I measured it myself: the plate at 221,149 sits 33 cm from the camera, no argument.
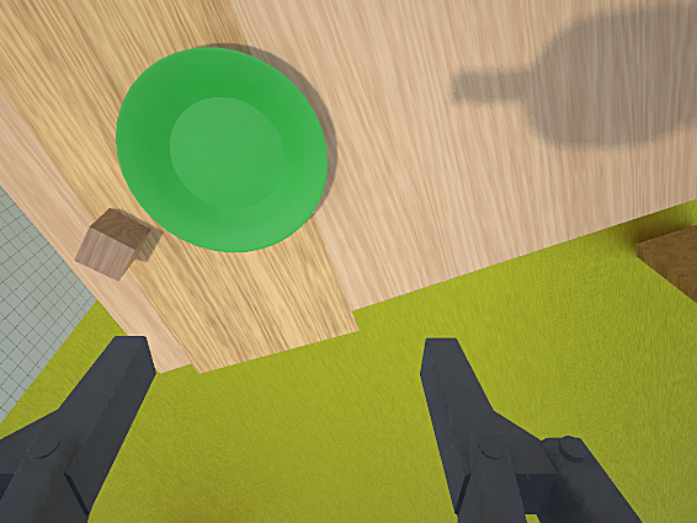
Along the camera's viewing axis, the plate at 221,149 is 33 cm out.
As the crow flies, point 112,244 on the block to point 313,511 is 203 cm.
